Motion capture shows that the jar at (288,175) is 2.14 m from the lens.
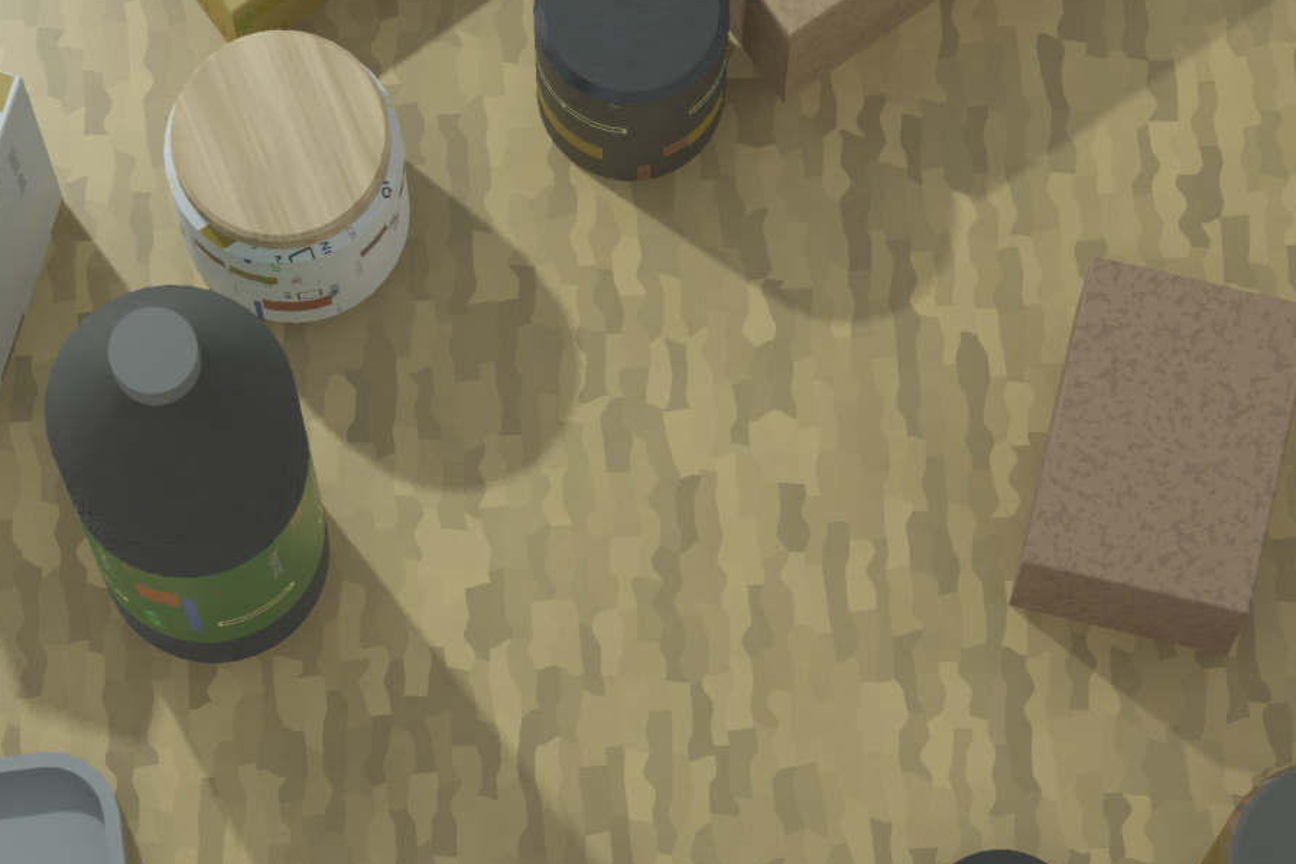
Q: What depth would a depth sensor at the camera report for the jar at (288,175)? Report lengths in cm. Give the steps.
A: Distance = 214.0 cm (given)
There's nothing to calculate: the depth is 214.0 cm.
